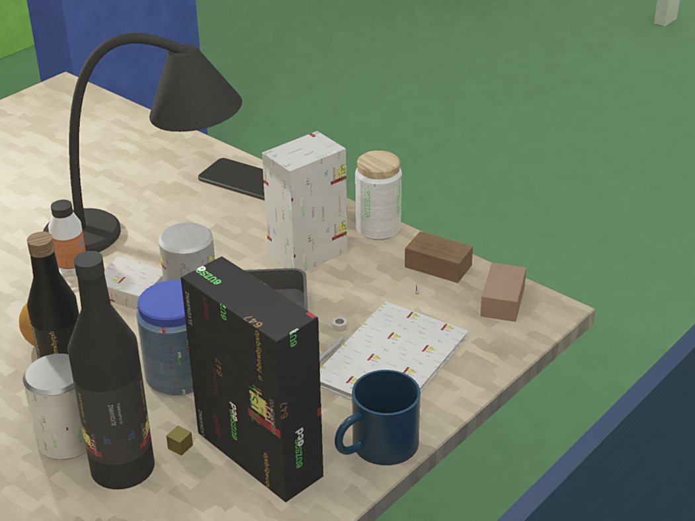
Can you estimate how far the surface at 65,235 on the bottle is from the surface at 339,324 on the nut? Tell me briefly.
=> About 41 cm.
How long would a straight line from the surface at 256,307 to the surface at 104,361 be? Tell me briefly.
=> Around 17 cm, point to point.
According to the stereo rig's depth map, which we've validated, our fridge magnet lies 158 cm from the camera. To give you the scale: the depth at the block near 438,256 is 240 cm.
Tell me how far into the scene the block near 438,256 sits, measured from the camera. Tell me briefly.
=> Depth: 240 cm.
